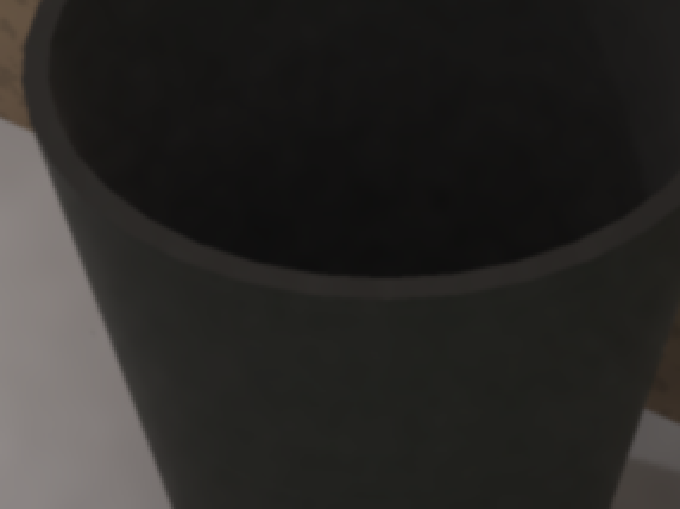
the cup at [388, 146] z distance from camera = 28.1 cm
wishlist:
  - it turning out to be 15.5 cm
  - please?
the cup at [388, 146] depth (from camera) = 28.1 cm
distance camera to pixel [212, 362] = 21.4 cm
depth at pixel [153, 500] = 30.1 cm
